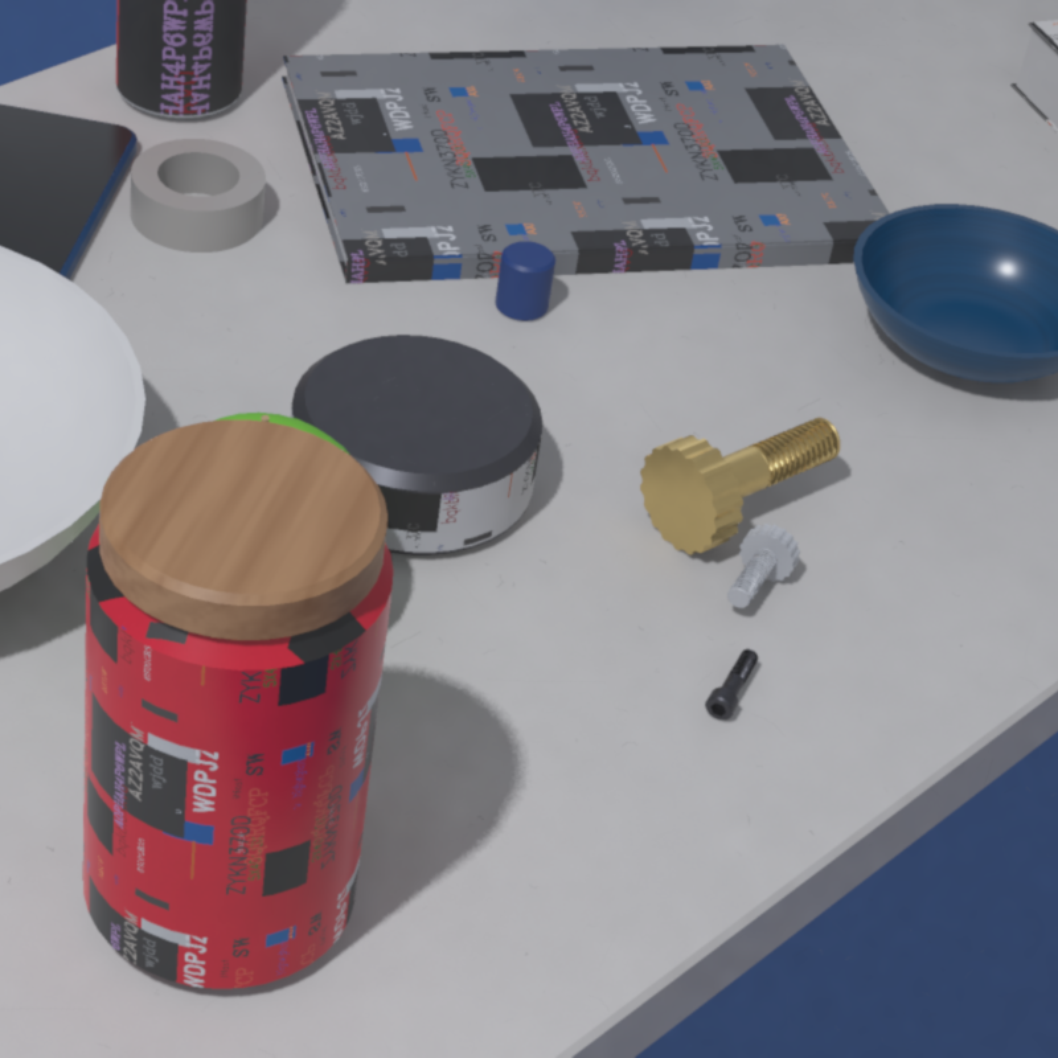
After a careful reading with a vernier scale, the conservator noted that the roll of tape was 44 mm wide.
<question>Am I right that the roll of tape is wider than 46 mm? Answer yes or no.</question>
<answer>No.</answer>
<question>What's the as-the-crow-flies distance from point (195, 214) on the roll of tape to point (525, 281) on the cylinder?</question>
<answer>112 mm.</answer>
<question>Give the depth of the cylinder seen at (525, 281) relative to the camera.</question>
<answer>790 mm.</answer>
